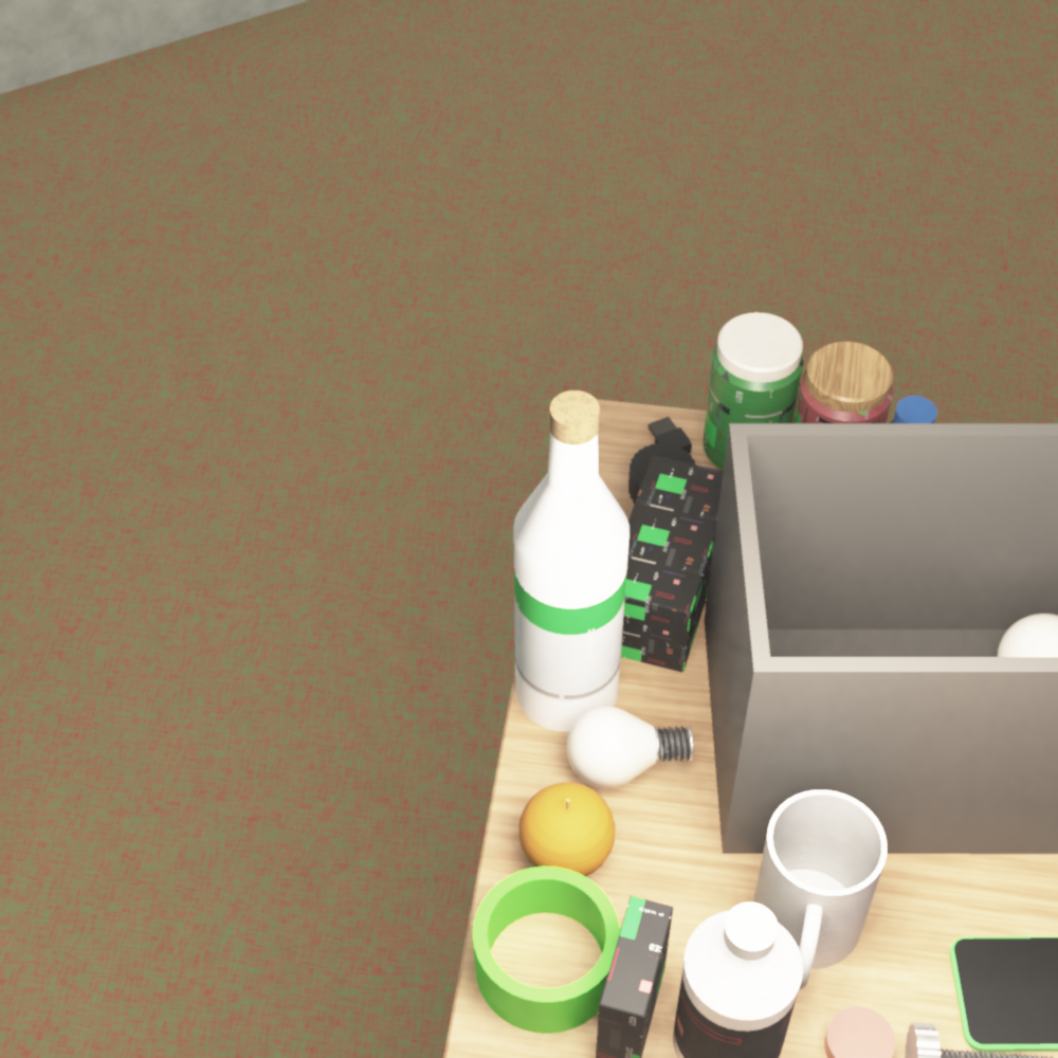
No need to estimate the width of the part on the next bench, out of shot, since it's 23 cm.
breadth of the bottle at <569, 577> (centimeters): 7.4
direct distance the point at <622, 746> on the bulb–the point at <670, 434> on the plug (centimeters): 33.3
